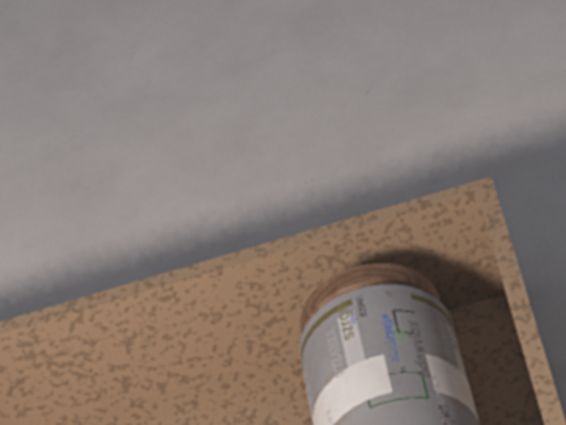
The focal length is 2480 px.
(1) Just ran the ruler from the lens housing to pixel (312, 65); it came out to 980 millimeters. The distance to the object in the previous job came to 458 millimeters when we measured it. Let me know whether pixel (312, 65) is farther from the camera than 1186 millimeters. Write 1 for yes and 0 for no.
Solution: 0
